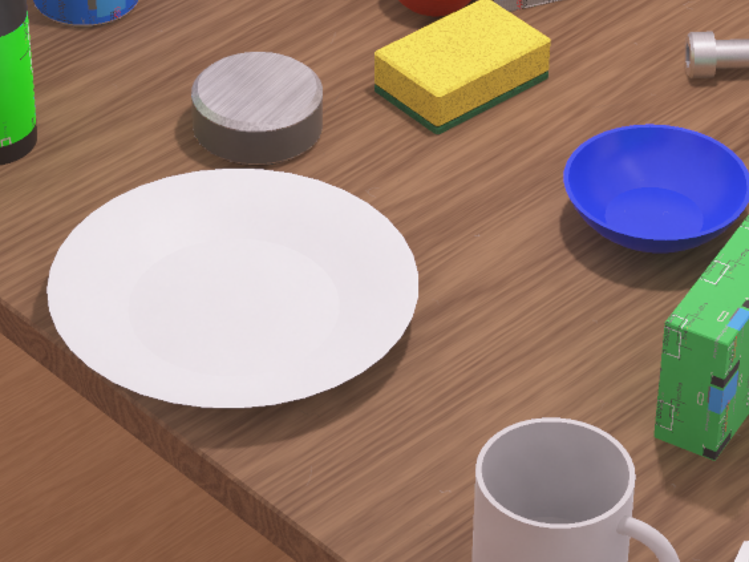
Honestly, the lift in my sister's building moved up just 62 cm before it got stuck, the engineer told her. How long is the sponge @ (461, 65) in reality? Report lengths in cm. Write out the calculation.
Distance from the camera ≈ 190.5 cm
Endpoints: (389, 101), (534, 29)
Apparent size = sqrt((534 - 389)^2 + (101 - 29)^2) = 162 px
Focal length ≈ 2880 px
Actual size = distance from the camera * apparent size / focal length = 190.5 * 162 / 2880 = 10.7 cm
